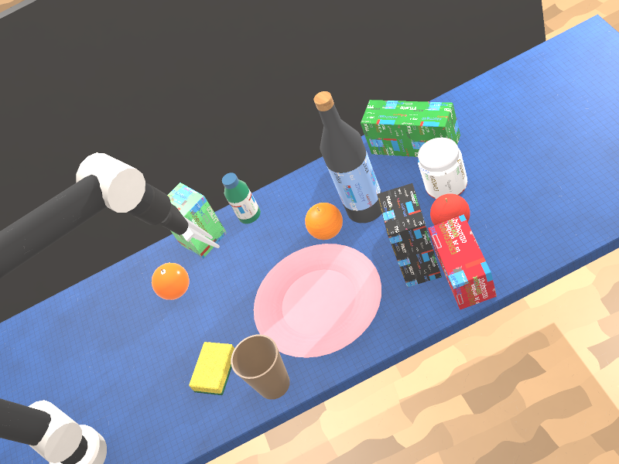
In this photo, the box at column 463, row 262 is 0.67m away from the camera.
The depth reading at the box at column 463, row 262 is 0.67m.
